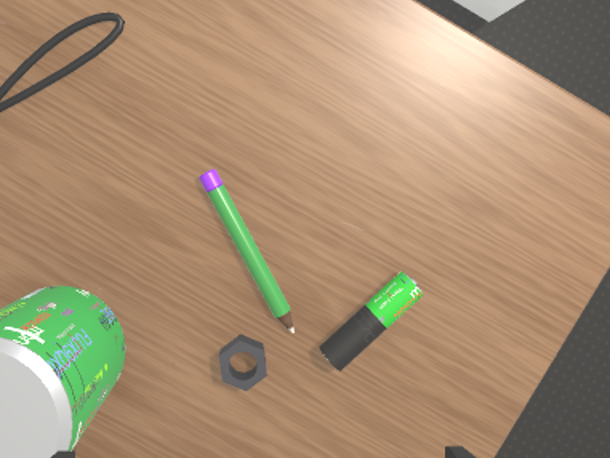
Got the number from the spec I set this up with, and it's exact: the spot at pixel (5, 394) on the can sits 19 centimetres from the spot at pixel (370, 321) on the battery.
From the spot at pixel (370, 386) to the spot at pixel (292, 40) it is 20.9 centimetres.
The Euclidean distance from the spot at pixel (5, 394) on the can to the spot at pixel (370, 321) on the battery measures 19 centimetres.
